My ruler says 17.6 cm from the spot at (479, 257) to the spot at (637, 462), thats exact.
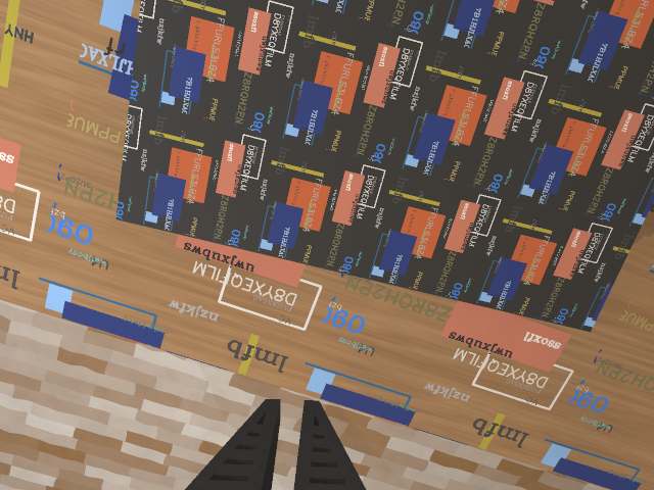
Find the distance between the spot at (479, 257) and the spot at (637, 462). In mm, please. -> 176
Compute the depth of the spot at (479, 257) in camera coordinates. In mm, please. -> 212
